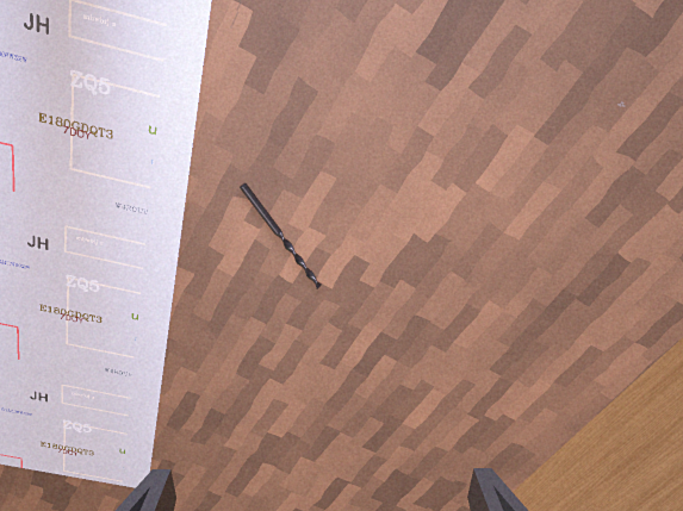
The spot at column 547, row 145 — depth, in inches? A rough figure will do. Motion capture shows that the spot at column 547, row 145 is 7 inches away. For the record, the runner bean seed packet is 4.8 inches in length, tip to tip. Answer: 7 inches
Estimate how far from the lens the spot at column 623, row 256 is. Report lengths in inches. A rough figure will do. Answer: Around 8 inches
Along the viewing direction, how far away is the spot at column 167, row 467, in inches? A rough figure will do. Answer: Around 10 inches
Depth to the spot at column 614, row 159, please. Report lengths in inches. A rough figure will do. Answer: Around 7 inches
